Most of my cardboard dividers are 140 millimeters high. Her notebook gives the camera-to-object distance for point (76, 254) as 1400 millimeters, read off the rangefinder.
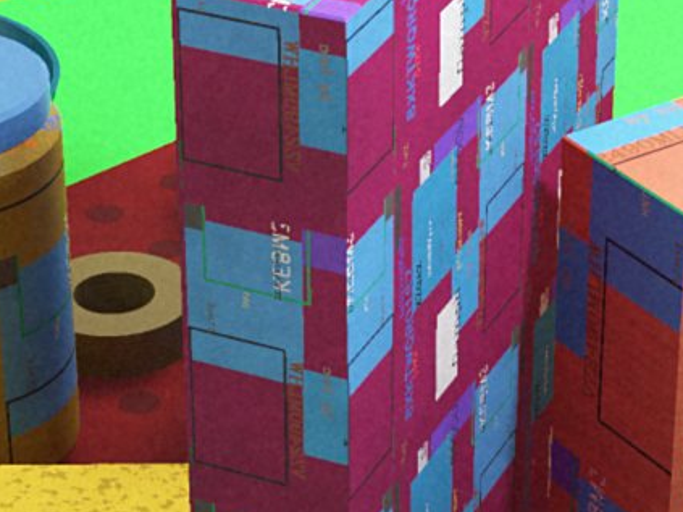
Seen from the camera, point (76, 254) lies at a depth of 1400 millimeters.
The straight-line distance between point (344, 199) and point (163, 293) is 420 millimeters.
